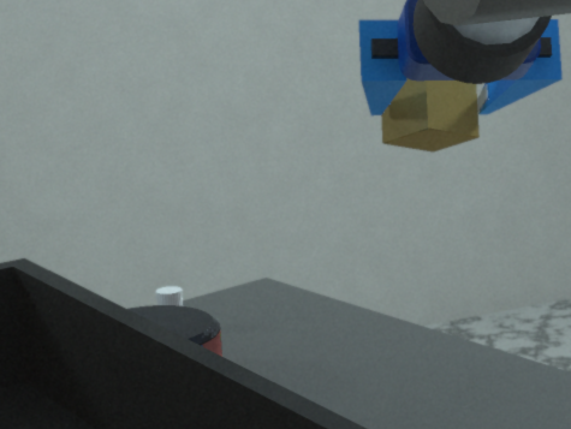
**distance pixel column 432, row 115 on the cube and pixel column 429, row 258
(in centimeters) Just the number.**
288.7

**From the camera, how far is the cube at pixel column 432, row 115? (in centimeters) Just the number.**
95.4

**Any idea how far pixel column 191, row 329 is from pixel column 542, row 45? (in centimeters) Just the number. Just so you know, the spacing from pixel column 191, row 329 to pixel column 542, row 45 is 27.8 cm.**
27.8

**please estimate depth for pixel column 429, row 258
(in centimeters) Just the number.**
406

